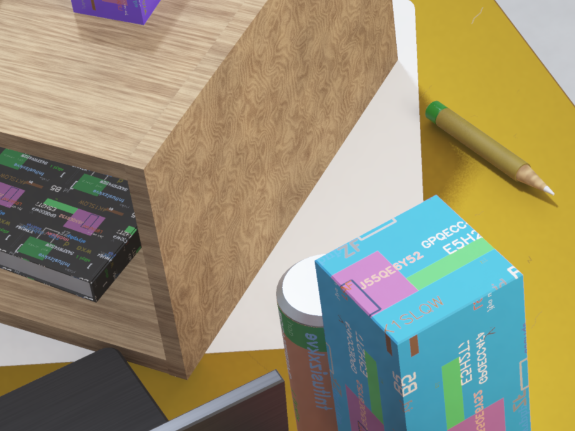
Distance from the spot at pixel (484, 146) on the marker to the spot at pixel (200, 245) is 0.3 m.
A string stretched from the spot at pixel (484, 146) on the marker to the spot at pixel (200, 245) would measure 0.3 m.
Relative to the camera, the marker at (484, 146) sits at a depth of 1.9 m.
